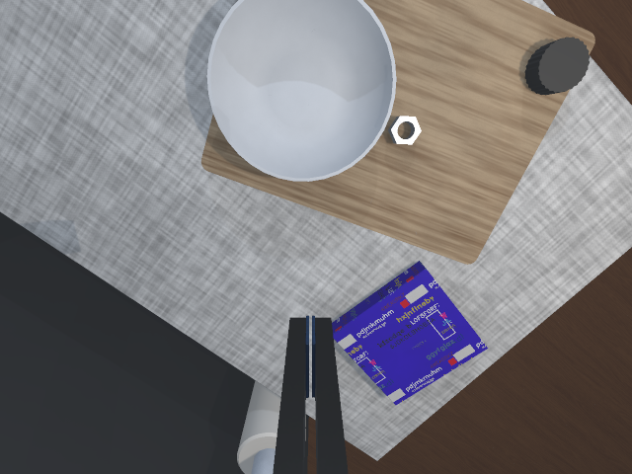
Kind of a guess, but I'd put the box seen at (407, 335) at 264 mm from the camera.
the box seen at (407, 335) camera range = 368 mm
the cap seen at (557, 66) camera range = 291 mm
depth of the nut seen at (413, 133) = 316 mm
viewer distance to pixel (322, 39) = 296 mm
